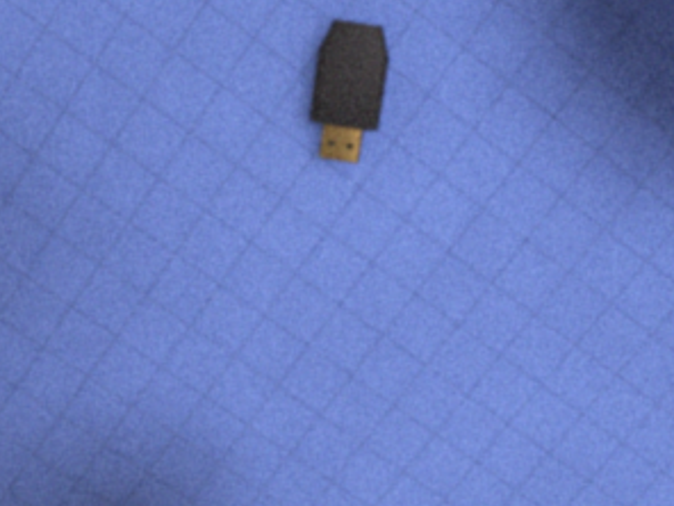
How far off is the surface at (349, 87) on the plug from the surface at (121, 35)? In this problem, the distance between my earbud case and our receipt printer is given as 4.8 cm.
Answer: Roughly 4.7 cm in a straight line.
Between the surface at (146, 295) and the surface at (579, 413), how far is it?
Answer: Looks like 9.7 cm.
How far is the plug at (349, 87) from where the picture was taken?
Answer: Looks like 17.7 cm.
